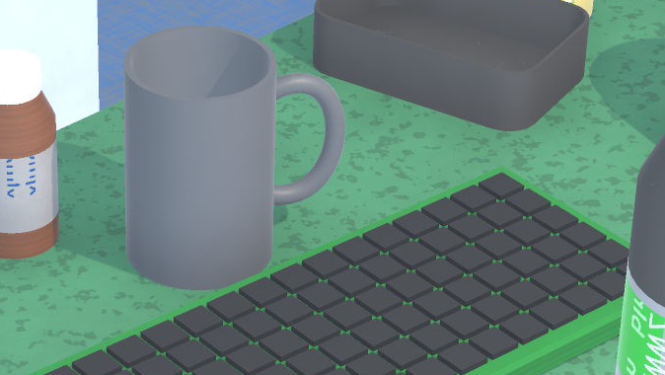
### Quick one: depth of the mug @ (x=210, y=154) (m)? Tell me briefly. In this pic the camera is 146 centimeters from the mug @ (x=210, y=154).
From what you told me, 1.46 metres.

